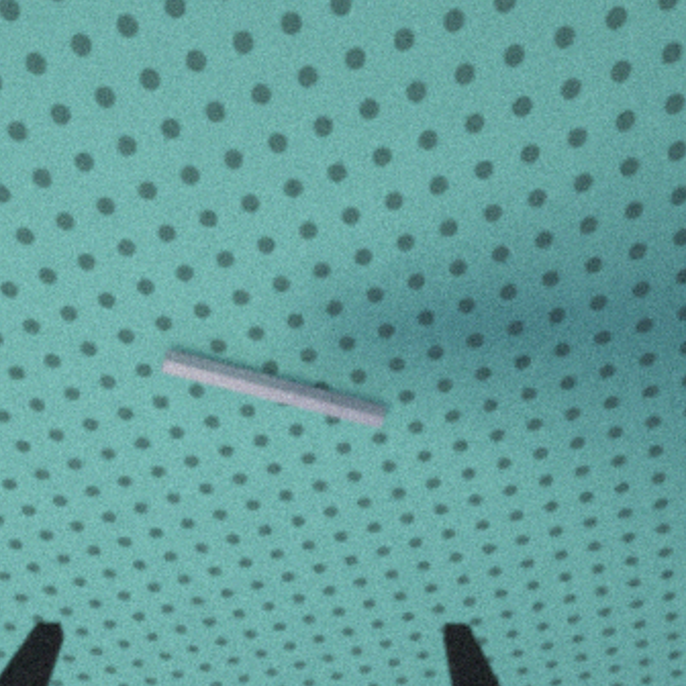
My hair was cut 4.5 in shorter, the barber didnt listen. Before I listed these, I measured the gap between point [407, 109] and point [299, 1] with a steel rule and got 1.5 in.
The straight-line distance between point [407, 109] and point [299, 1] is 1.5 in.
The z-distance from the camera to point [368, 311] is 8.8 in.
